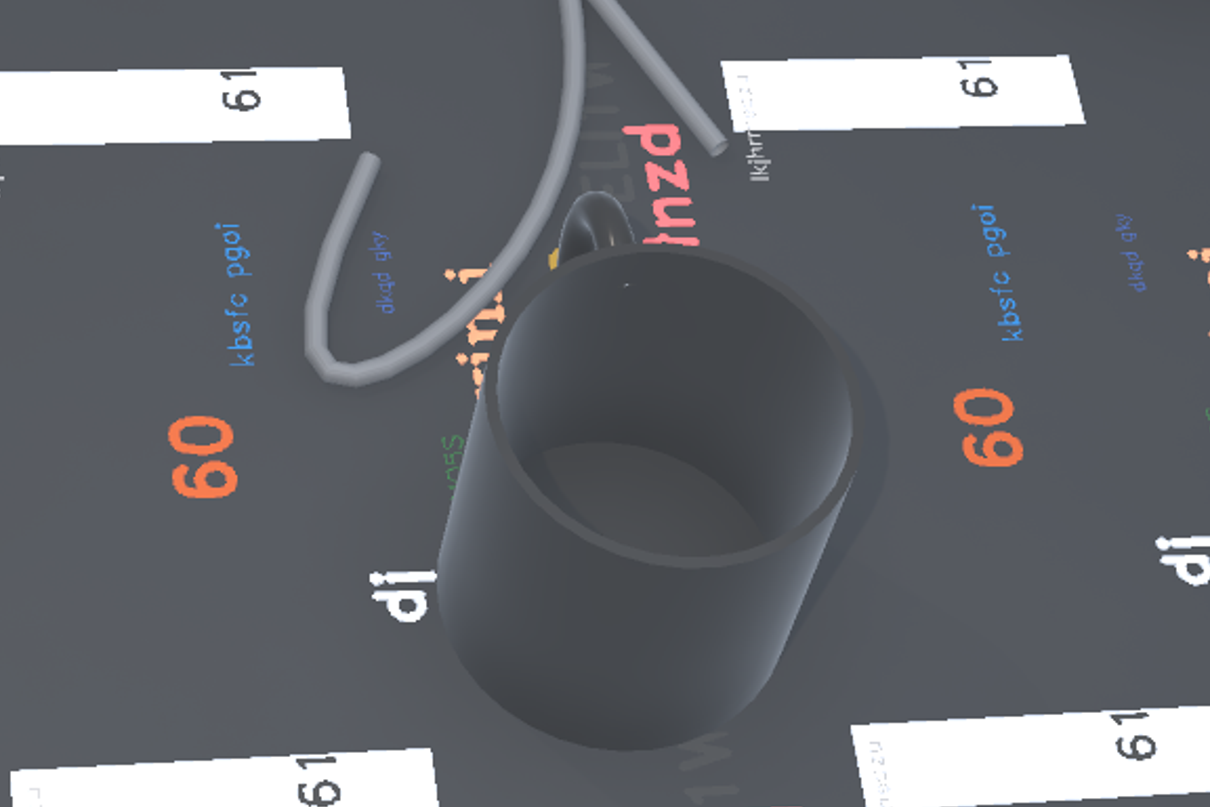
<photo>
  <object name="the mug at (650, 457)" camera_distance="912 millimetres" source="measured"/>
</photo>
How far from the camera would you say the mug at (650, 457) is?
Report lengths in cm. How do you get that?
Depth = 91.2 cm (your figure)
So the depth is 91.2 cm.
